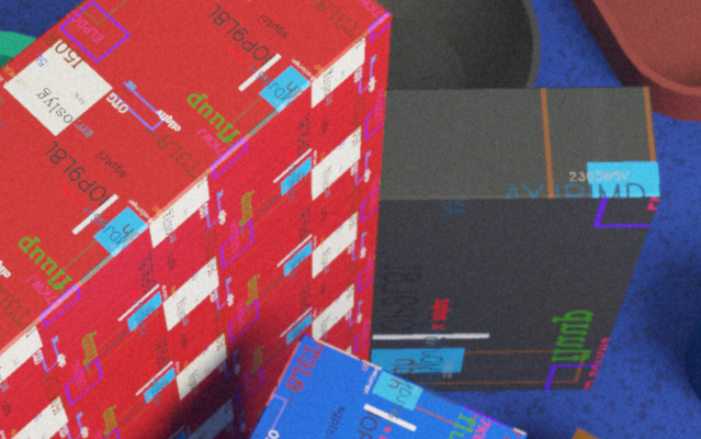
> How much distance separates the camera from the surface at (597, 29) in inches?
32.3
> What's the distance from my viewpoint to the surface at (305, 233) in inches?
22.2
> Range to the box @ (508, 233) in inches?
24.7
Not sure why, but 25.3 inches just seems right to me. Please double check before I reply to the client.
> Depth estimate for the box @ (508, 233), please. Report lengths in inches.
24.7
